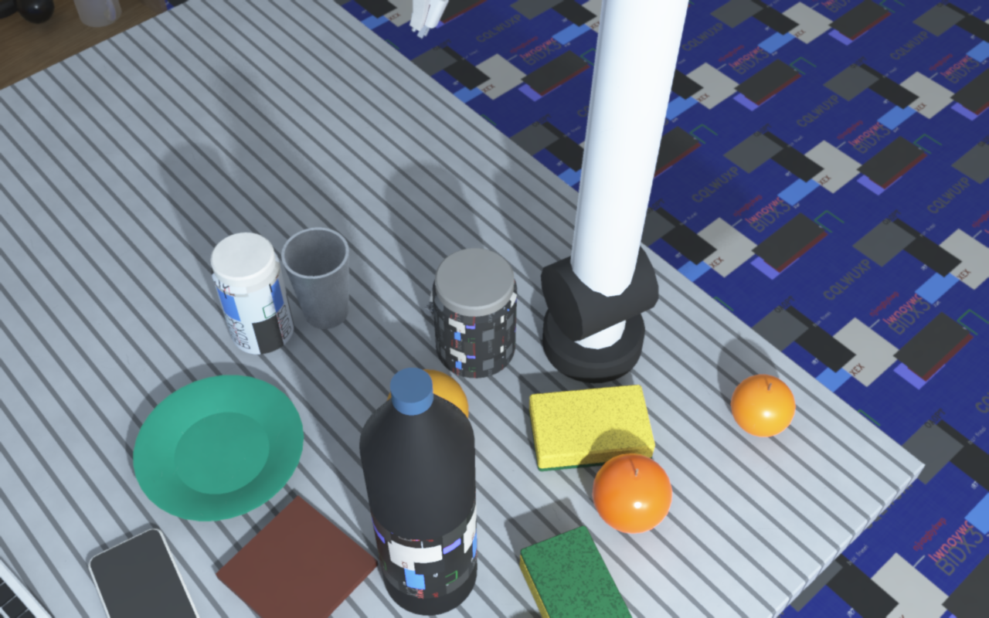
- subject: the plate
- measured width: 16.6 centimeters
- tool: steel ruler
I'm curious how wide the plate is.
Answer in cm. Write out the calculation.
True size = 16.6 cm (your figure)
There's nothing to calculate: the width is 16.6 cm.
